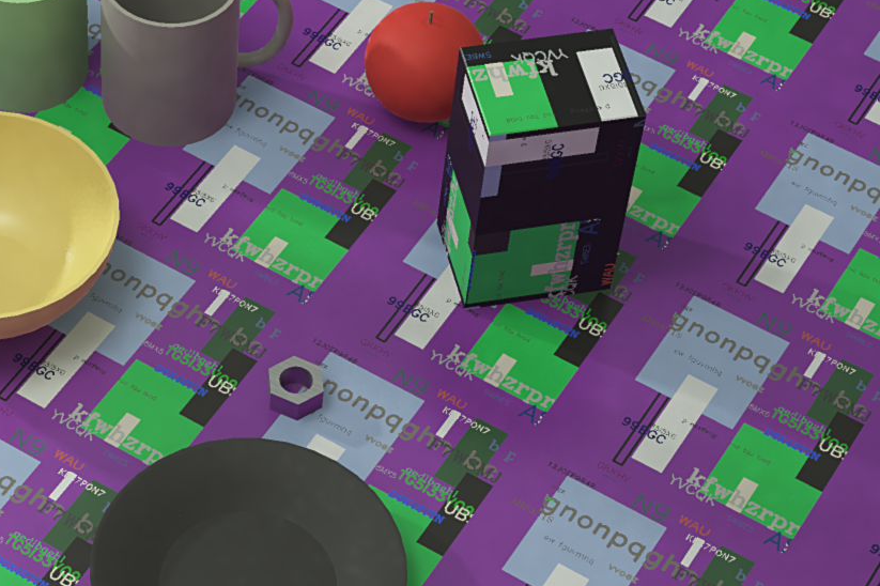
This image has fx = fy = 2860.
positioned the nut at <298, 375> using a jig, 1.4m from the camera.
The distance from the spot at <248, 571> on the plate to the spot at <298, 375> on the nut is 0.11m.
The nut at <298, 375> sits 1.4m from the camera.
